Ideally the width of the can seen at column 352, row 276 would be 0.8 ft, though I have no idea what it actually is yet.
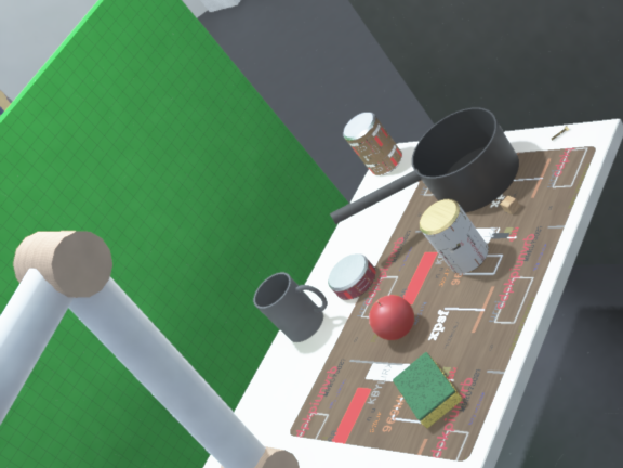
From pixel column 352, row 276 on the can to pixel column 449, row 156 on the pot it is 1 ft.
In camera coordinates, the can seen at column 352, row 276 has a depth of 5.6 ft.
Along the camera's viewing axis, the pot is 6 ft out.
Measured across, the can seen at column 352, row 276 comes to 0.3 ft.
